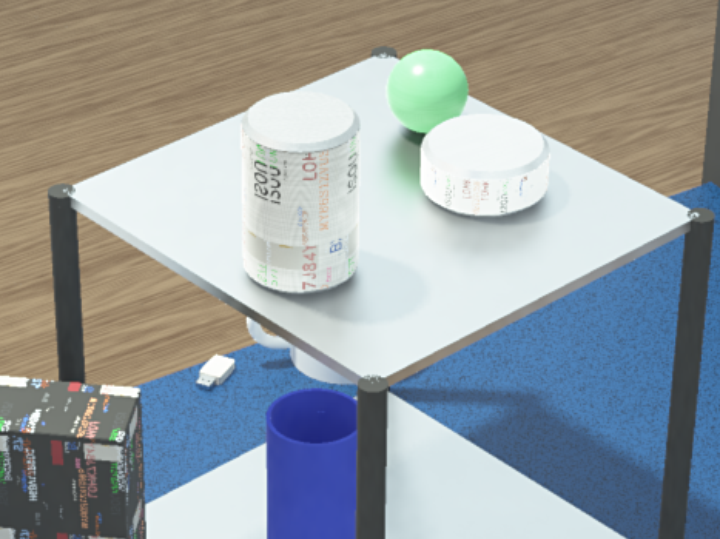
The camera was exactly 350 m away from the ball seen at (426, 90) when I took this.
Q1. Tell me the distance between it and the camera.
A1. It looks closer to 1.95 m, so I'd double-check that 350 m.

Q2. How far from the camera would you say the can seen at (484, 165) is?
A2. about 1.88 m

